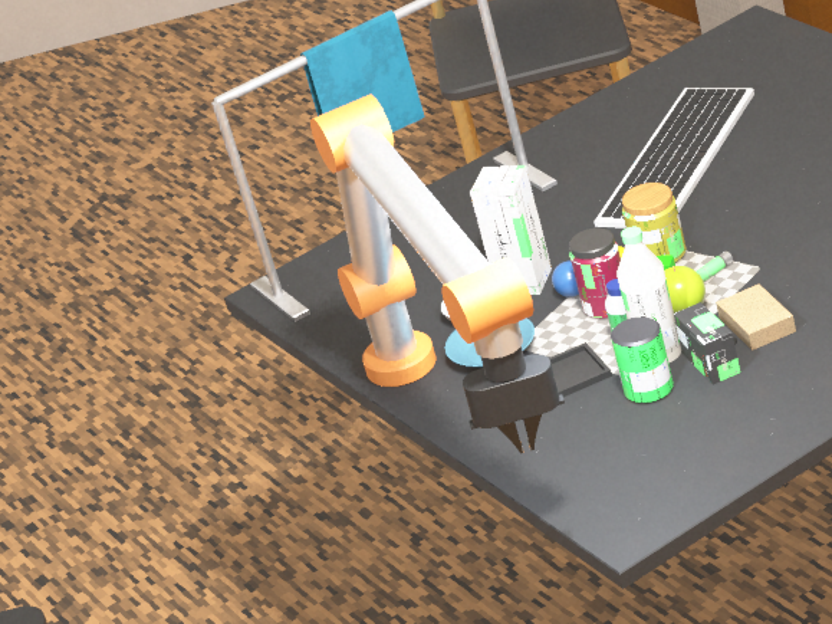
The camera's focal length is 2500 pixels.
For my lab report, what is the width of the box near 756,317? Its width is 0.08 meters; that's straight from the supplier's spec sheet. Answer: 0.08 meters
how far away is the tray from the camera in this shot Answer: 3.62 meters
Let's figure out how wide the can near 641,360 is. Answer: 0.07 meters
